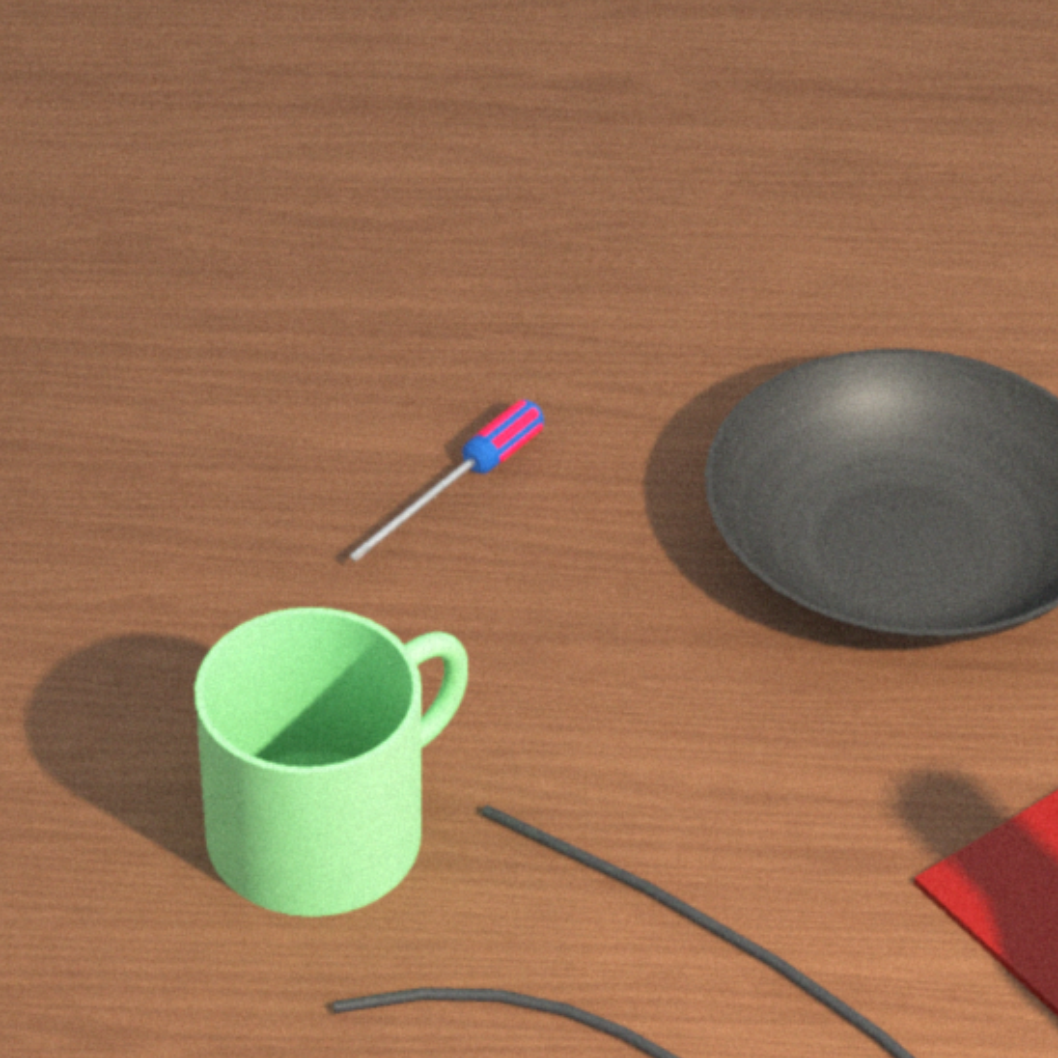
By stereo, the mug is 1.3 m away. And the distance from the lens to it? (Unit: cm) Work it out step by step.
Distance from the camera ≈ 130.0 cm (from the question)
There's nothing to calculate: the depth is 130.0 cm.
